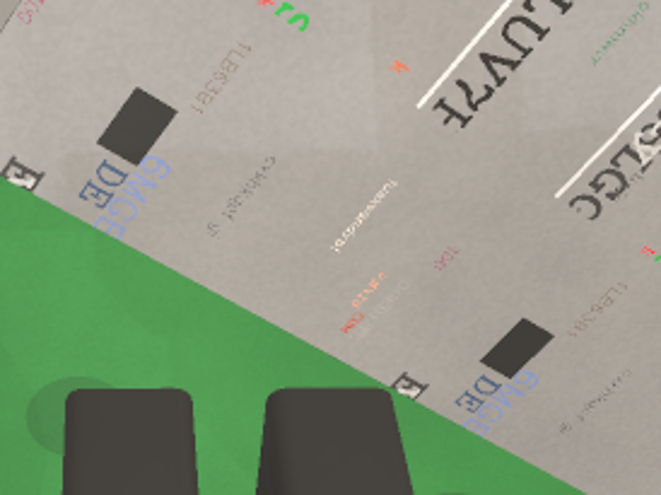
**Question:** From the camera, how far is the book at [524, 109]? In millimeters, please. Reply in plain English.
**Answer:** About 150 millimeters.

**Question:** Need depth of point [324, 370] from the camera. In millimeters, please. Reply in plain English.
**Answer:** Around 211 millimeters.

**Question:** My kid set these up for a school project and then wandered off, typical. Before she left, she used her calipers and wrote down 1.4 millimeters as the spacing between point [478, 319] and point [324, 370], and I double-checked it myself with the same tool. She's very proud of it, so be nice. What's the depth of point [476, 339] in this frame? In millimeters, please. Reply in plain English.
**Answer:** Around 167 millimeters.

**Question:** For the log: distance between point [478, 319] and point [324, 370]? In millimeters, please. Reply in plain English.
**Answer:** I think there's been a mix-up: it looks like 51 millimeters, not 1.4 millimeters.

